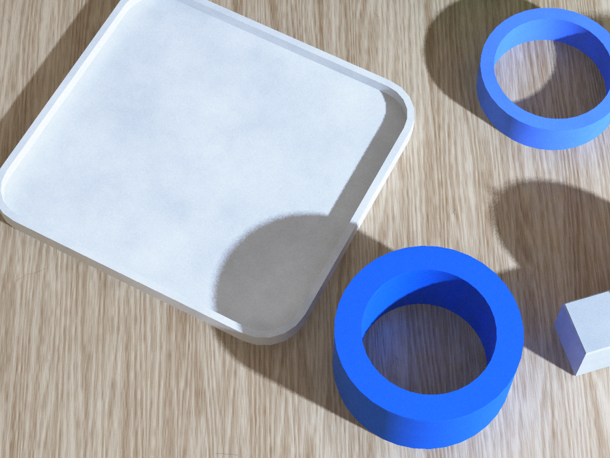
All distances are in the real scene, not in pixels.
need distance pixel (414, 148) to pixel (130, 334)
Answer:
They're about 216 mm apart.
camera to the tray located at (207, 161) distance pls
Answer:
Maybe 896 mm.
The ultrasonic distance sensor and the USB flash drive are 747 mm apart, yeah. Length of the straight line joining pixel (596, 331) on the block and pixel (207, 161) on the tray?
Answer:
The distance is about 264 mm.
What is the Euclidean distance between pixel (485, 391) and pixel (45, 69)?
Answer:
Somewhere around 364 mm.
